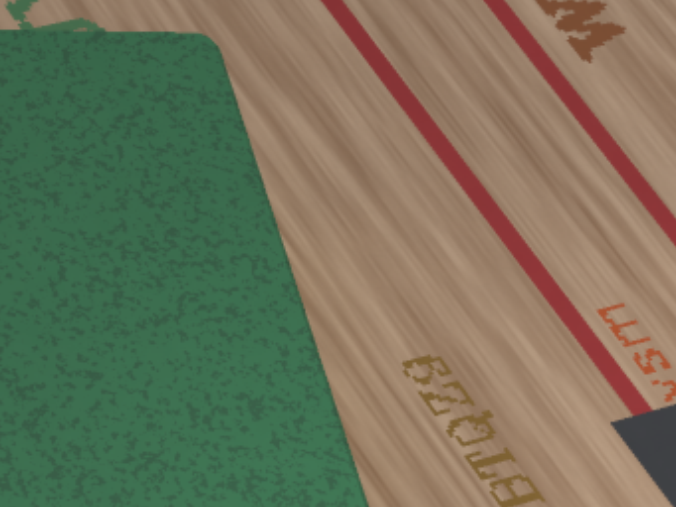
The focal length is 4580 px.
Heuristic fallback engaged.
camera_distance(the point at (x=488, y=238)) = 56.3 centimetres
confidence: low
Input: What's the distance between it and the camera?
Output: Seen from the camera, the point at (x=488, y=238) lies at a depth of 64.8 centimetres.
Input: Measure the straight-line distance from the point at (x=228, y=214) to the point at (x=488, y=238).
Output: Going straight from the point at (x=228, y=214) to the point at (x=488, y=238) covers 6.5 centimetres.
